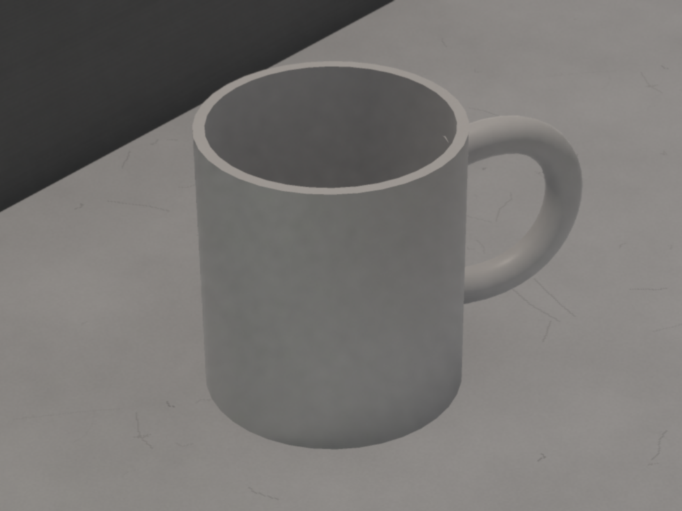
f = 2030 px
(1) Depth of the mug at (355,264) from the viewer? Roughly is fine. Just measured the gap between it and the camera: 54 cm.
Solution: 54 cm
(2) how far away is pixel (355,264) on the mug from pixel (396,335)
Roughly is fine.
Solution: 3 cm
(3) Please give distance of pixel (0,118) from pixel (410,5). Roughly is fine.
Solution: 21 cm
